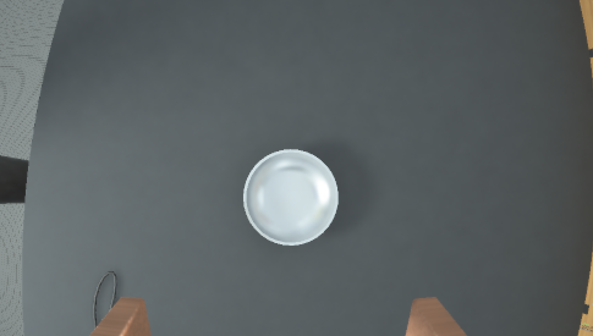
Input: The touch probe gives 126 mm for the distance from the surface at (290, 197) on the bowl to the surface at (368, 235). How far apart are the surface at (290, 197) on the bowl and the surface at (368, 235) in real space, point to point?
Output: 126 mm
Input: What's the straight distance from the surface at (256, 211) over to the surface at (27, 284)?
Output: 361 mm
